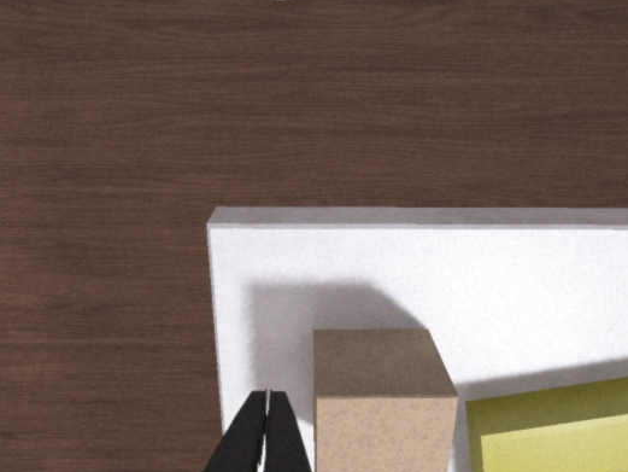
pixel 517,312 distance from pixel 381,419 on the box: 94 millimetres
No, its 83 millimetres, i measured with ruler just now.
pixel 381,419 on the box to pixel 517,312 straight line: 83 millimetres
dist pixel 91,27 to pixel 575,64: 986 millimetres
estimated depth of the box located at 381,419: 172 millimetres
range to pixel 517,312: 208 millimetres
